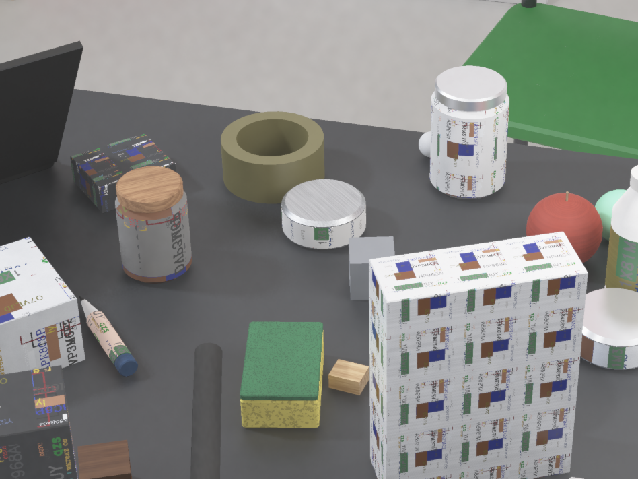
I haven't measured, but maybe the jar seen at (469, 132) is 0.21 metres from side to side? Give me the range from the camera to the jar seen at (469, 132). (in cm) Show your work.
Actual span ≈ 7.8 cm
Edge pixels: (430, 131), (506, 134)
Span in pixels = √((506 - 430)² + (134 - 131)²) = 76 px
Focal length ≈ 1560 px
Depth = focal length × actual span / span in pixels = 1560 × 7.8 / 76 = 160.1 cm
